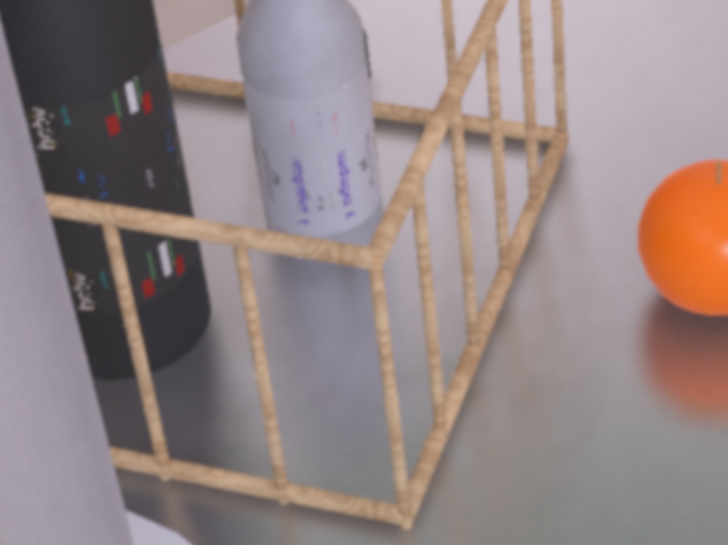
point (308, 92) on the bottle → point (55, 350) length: 40.6 cm
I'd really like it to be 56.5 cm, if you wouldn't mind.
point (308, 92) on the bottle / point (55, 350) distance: 40.6 cm
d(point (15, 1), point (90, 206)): 8.3 cm
